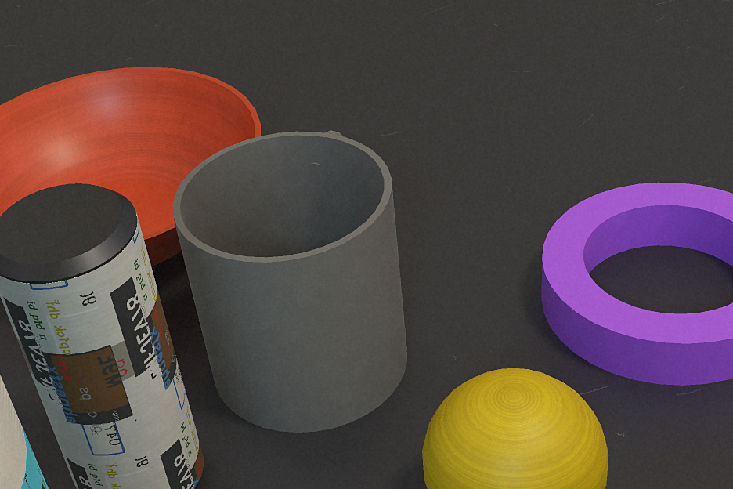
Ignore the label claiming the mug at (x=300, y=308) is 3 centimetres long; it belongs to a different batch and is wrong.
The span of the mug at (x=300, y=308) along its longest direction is 13 centimetres.
